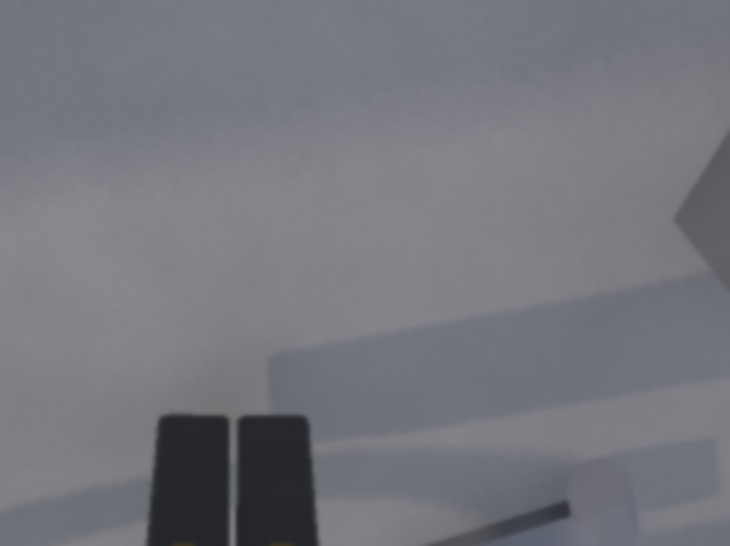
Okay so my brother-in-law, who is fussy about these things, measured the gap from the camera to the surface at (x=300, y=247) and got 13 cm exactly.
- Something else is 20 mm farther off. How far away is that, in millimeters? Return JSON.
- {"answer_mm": 150}
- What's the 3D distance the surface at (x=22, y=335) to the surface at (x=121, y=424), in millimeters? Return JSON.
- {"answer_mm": 25}
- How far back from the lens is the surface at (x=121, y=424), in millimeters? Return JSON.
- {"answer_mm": 146}
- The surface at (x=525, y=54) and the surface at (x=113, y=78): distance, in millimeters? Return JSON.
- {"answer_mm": 51}
